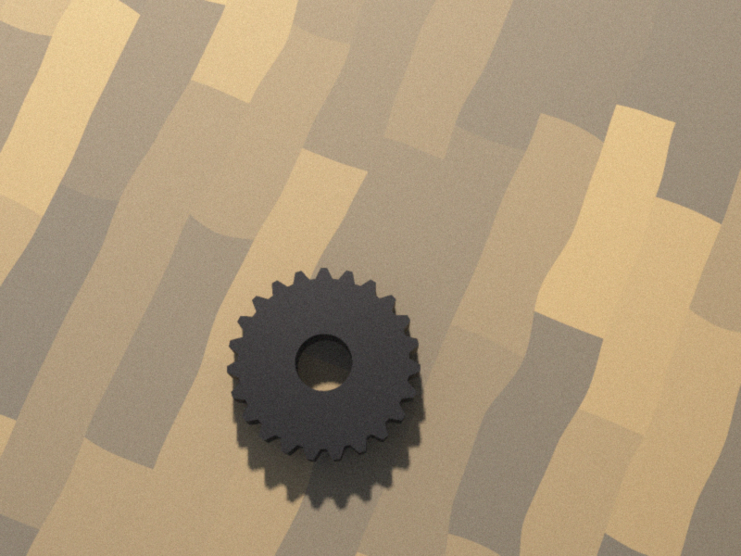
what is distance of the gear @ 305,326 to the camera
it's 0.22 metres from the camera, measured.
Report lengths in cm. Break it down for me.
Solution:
Distance from the camera ≈ 22.0 cm (from the question)
No estimate is needed, so the answer is 22.0 cm.
